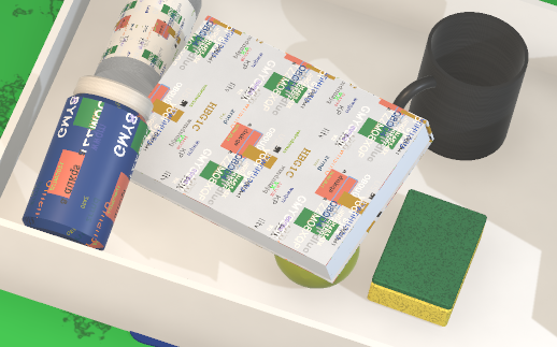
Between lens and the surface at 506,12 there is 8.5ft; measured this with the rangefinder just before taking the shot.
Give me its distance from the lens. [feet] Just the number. 8.5
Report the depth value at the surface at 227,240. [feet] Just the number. 8.2
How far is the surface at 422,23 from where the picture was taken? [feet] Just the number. 8.6
